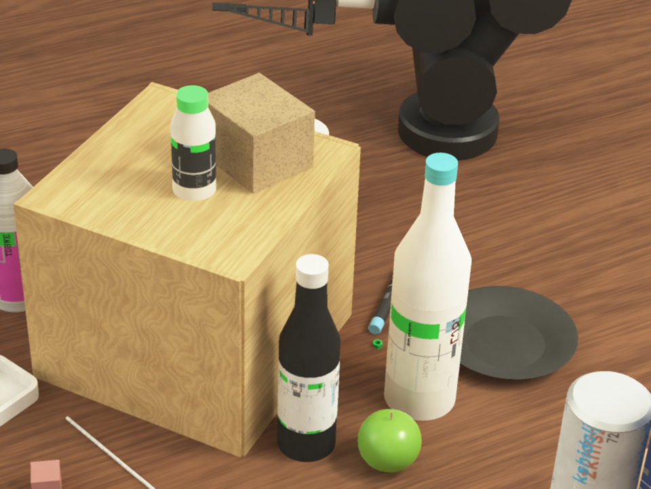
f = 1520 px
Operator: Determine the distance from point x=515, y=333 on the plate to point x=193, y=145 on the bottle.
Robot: That's roughly 458 mm.
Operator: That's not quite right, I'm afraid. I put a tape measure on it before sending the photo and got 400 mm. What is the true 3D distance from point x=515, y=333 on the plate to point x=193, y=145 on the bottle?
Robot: I get 400 mm.
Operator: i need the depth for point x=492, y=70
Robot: Depth: 1668 mm.
